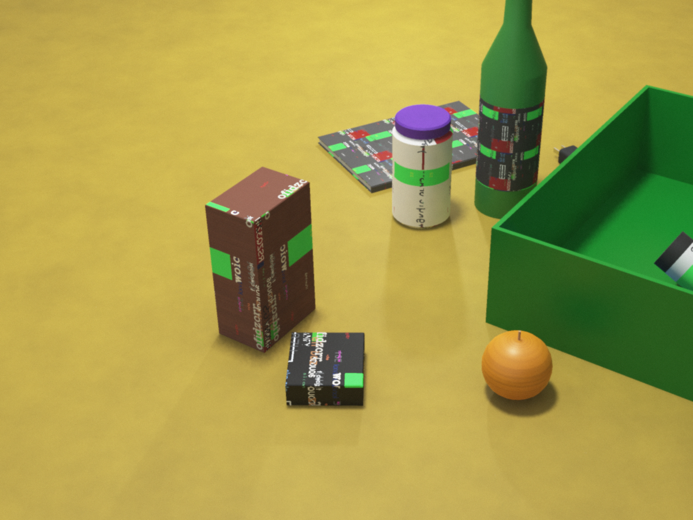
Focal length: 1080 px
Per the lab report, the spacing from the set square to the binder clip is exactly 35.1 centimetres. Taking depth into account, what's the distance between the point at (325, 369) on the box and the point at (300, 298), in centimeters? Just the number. 11.6
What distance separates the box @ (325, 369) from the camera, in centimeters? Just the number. 105.5
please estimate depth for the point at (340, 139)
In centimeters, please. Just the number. 148.8
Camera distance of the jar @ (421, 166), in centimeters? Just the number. 125.8
